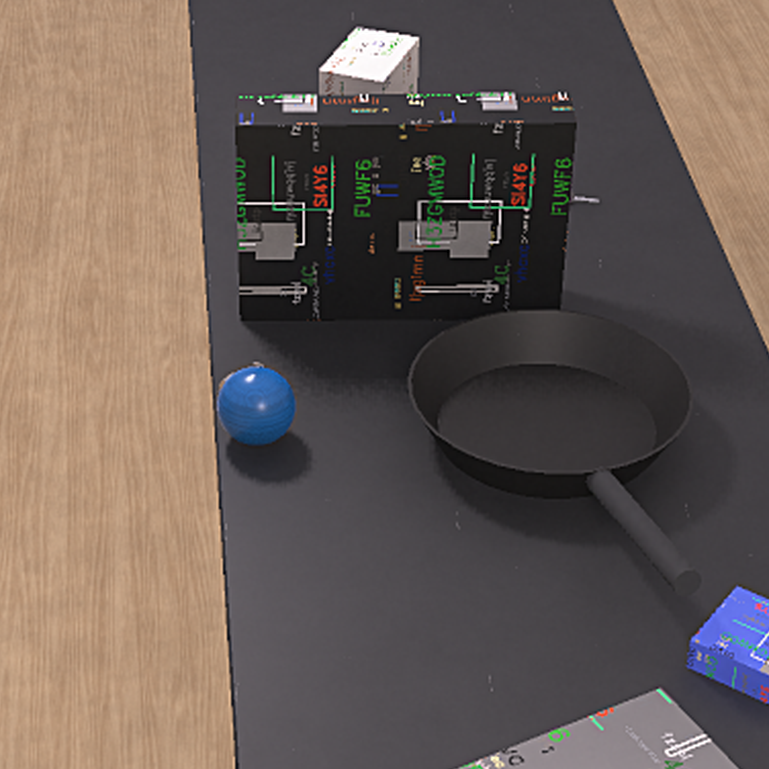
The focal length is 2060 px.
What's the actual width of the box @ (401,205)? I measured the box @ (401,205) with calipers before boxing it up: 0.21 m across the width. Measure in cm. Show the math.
Real size = 21.0 cm (your figure)
Answer: 21.0 cm
